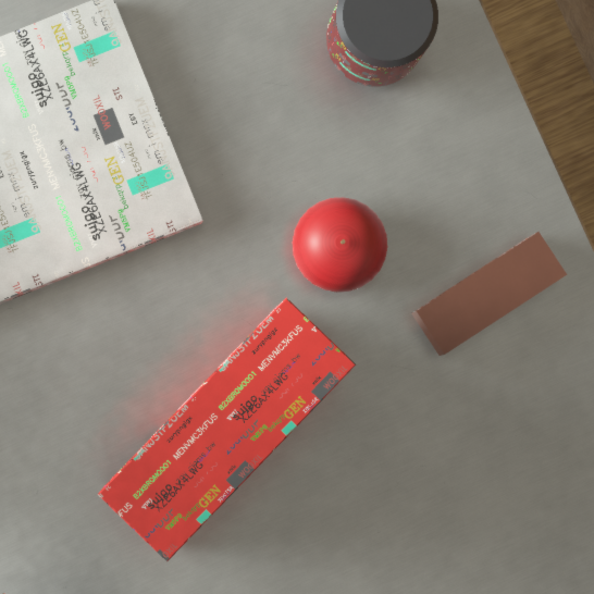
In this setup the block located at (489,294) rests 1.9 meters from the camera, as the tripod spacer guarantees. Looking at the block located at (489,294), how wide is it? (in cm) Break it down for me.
Distance: about 190.0 cm (as stated)
Edge pixels: (475, 272), (503, 315)
Apparent size = sqrt((503 - 475)^2 + (315 - 272)^2) = 51 px
Focal length: about 3040 px
Real size = distance * apparent size / focal length = 190.0 * 51 / 3040 = 3.2 cm
